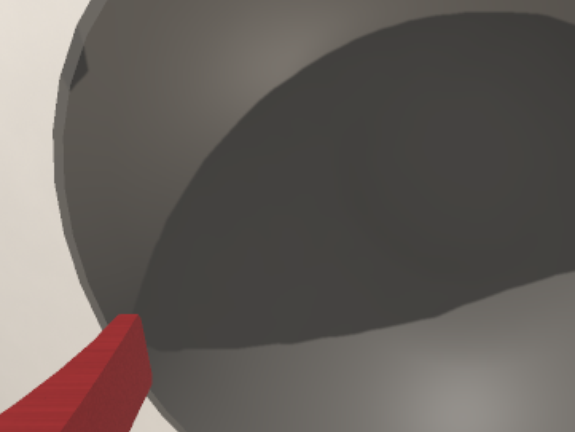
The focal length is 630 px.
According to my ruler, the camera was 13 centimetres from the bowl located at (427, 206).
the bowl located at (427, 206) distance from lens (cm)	13
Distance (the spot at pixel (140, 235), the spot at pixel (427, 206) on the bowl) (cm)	5.8
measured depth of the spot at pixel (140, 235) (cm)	13.1
